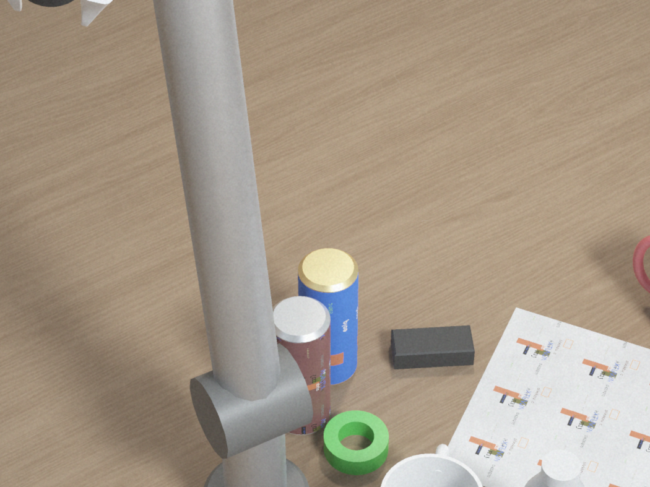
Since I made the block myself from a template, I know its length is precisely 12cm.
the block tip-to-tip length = 12cm
